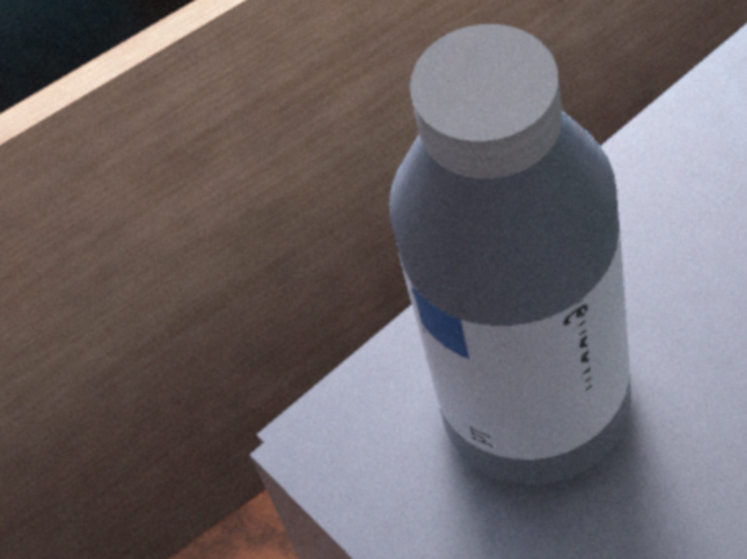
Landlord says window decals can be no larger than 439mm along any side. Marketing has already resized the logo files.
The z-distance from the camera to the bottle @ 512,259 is 373mm.
